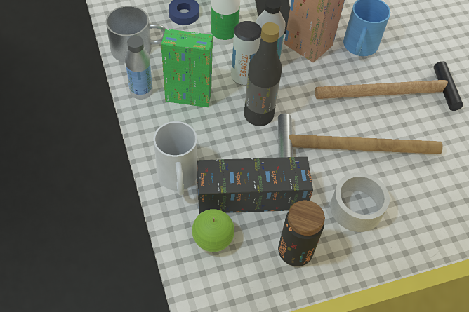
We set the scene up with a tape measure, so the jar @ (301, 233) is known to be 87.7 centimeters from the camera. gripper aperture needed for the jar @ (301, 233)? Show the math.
Depth ~ 87.7 cm (from the question)
Edge pixels: (283, 227), (319, 239)
Size in the image = sqrt((319 - 283)**2 + (239 - 227)**2) = 38 px
Focal length ~ 600 px
Physical size = depth * size in the image / focal length = 87.7 * 38 / 600 = 5.6 cm
